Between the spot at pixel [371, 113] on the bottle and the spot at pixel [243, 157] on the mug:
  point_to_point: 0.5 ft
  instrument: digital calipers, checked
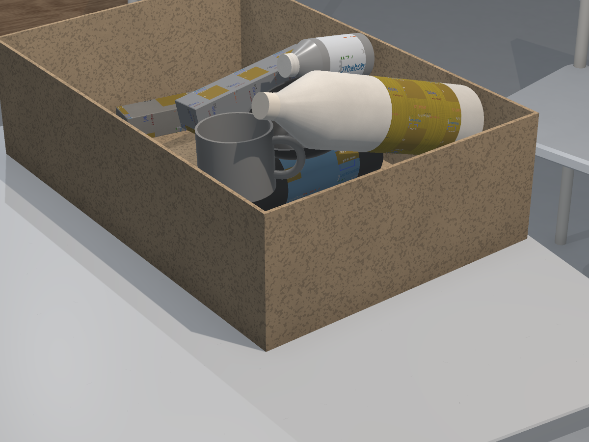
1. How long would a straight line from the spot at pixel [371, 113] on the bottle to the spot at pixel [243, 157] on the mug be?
Based on your figure, 0.5 ft.
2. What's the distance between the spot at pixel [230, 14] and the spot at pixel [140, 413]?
Straight line: 2.7 ft.
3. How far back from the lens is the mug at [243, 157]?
The depth is 5.1 ft.
